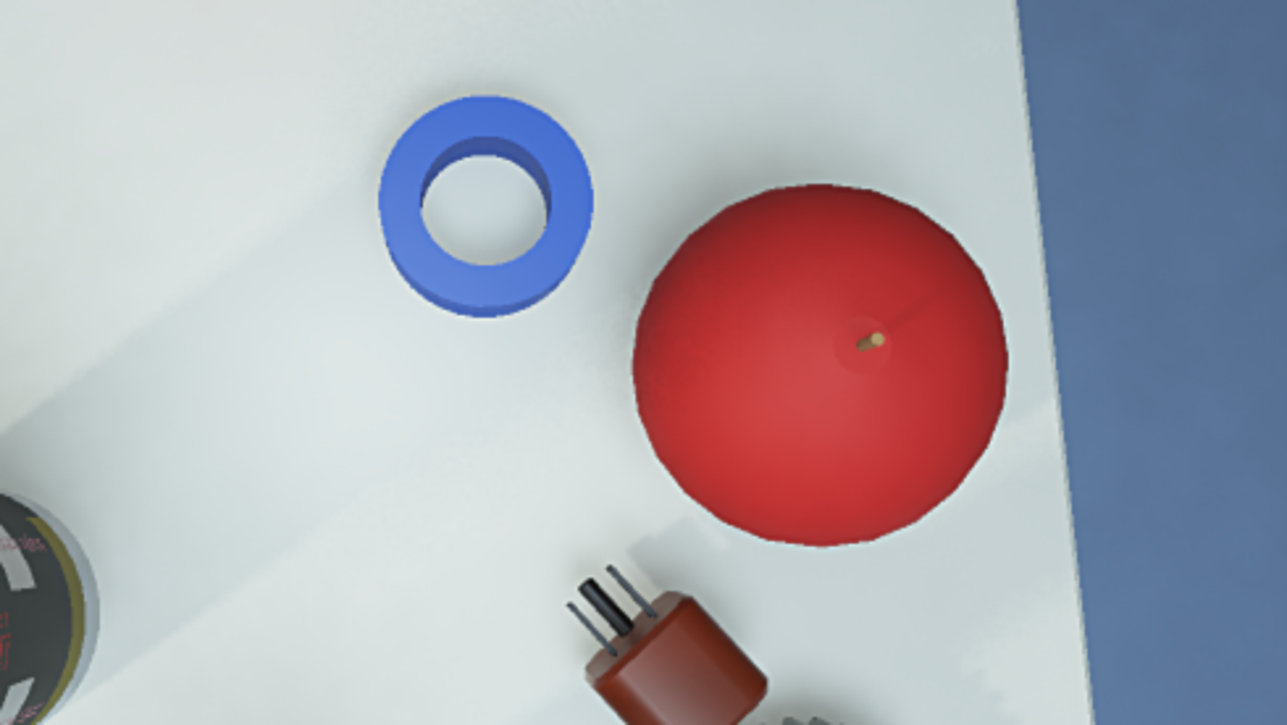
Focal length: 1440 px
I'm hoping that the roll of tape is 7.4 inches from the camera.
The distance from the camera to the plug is 12.7 inches.
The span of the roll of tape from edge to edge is 2 inches.
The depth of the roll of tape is 13.9 inches.
